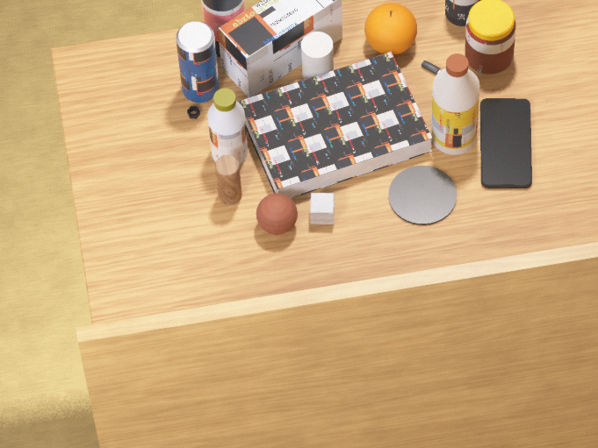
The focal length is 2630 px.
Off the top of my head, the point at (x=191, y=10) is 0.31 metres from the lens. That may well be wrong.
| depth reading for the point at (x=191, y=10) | 4.73 metres |
